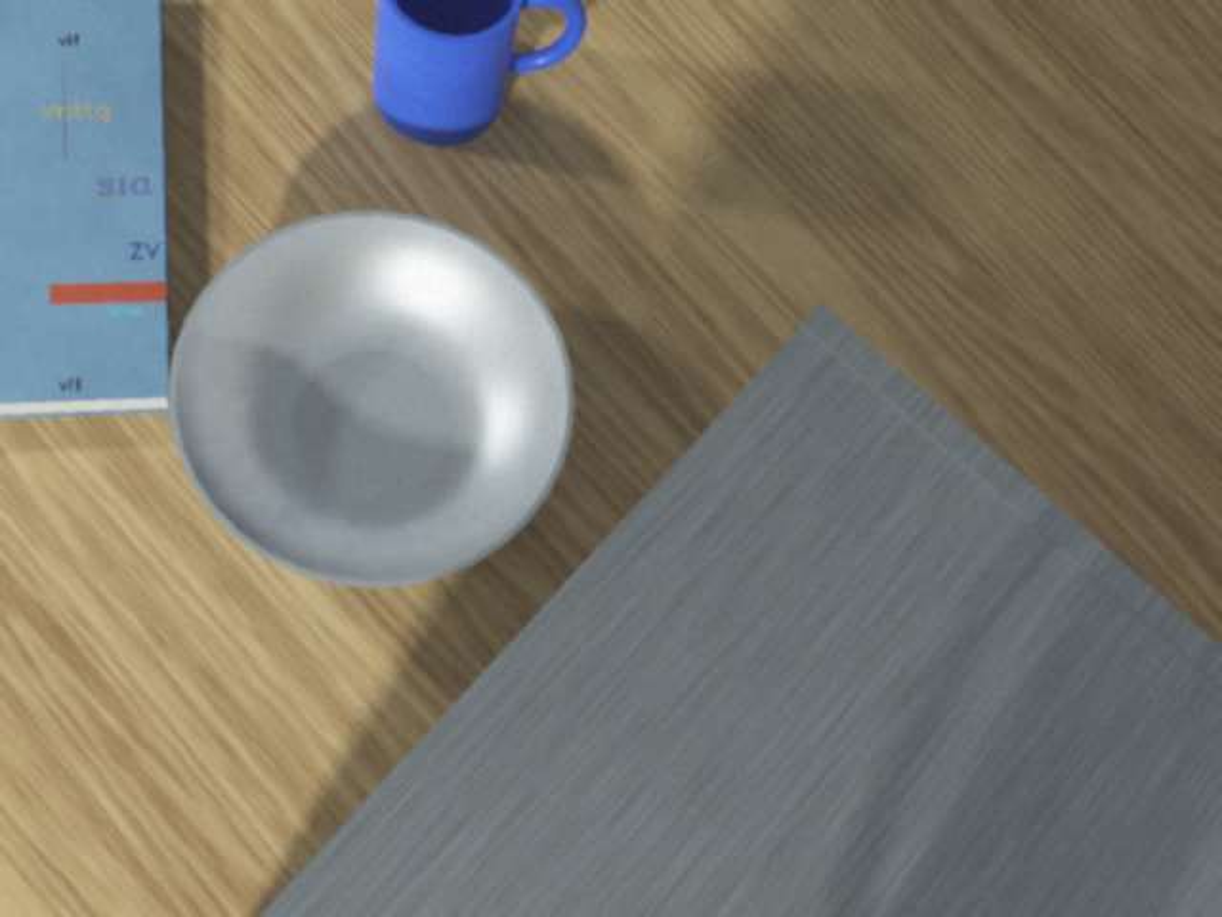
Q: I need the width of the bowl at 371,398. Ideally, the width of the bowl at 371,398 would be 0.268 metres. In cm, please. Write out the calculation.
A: Depth ≈ 77.3 cm
Opposite edges: (193, 310), (550, 488)
Size in pixels = √((550 - 193)² + (488 - 310)²) = 399 px
Focal length ≈ 1680 px
Actual size = depth · size in pixels / focal length = 77.3 · 399 / 1680 = 18.4 cm
